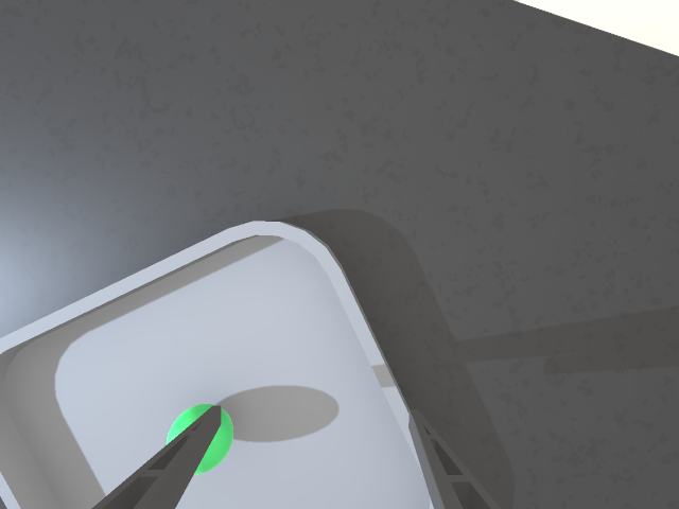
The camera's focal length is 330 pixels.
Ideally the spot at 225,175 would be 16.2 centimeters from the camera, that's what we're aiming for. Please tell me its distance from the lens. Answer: 19.4 centimeters, roughly.
